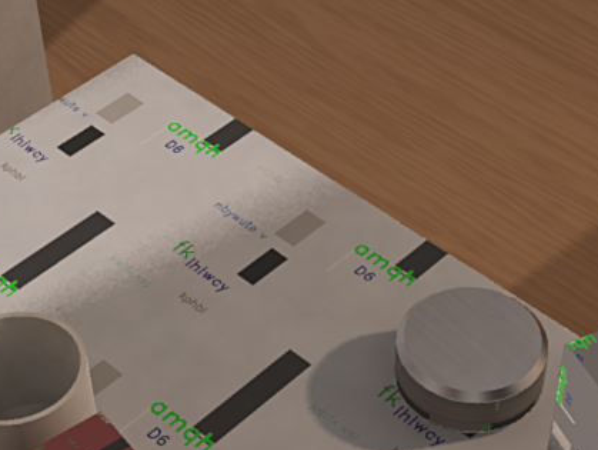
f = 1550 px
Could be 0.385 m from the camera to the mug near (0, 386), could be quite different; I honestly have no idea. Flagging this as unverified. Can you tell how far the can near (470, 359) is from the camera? Maybe 0.848 m.
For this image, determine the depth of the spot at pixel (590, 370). 0.674 m, roughly.
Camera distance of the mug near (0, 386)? 0.852 m, roughly.
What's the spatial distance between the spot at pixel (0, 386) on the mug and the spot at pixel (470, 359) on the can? Approximately 0.258 m.
